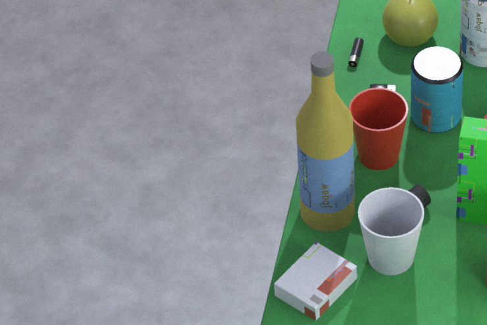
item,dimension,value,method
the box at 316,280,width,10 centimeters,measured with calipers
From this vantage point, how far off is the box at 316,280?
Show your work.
Real span = 10.0 cm, as given
Endpoints: (291, 304), (340, 256)
Apparent span = √((340 - 291)² + (304 - 256)²) = 69 px
Focal length ≈ 1960 px
Depth = focal length × real span / apparent span = 1960 × 10.0 / 69 = 284.1 cm
